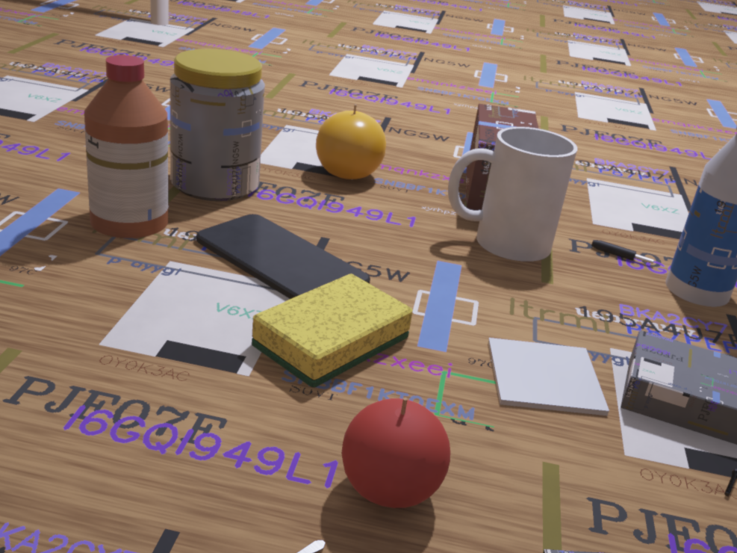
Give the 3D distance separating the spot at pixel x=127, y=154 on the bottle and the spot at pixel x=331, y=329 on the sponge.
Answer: About 23.8 centimetres
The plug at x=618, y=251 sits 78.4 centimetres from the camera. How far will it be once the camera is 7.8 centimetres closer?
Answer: 70.6 centimetres
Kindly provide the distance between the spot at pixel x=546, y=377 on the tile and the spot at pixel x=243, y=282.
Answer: About 25.1 centimetres
